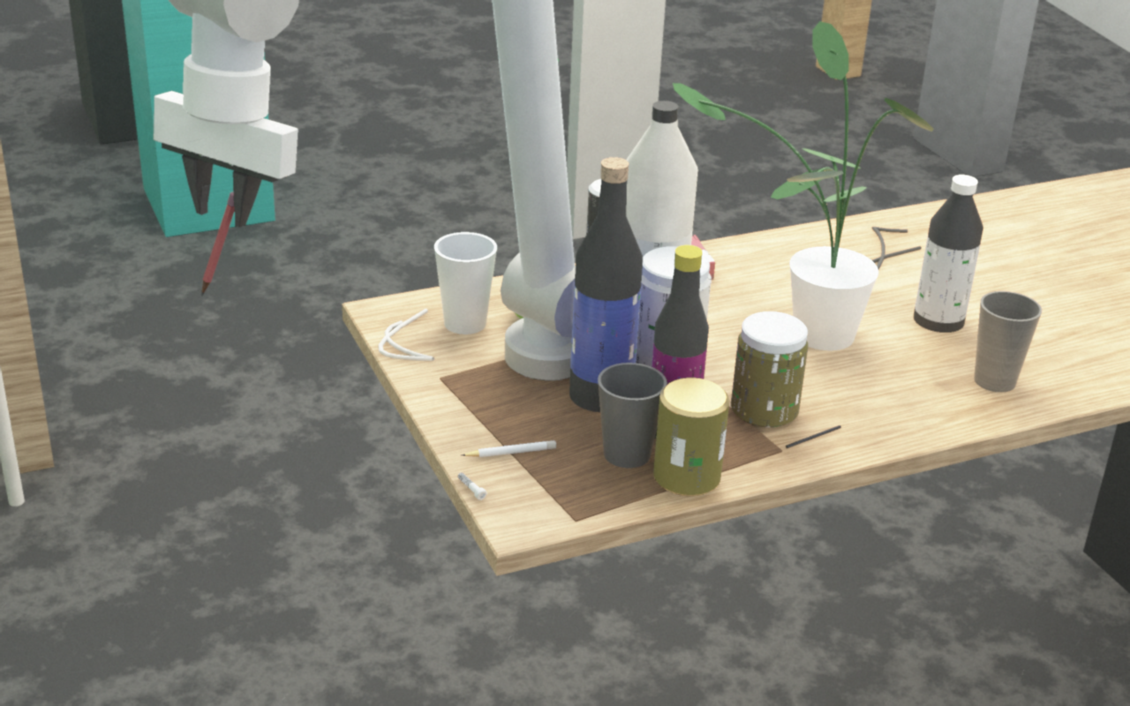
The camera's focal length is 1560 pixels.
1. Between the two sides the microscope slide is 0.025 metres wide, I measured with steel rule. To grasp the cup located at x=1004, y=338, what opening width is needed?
0.06 metres
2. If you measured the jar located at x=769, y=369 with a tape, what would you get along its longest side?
0.13 metres
